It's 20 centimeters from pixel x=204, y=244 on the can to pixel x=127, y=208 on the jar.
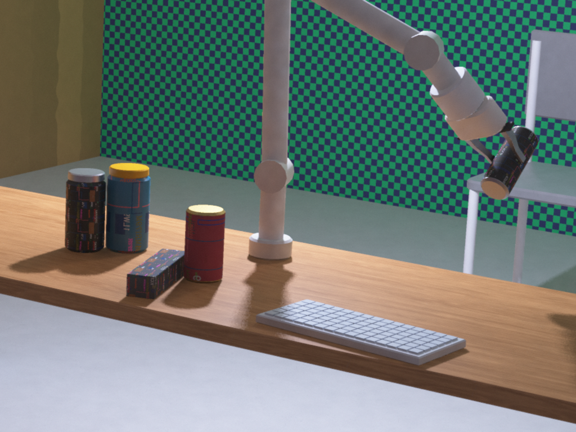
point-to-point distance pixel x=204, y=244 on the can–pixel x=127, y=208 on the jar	20 centimeters
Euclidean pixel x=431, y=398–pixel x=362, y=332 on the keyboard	155 centimeters
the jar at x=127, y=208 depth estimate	261 centimeters
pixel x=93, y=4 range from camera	611 centimeters
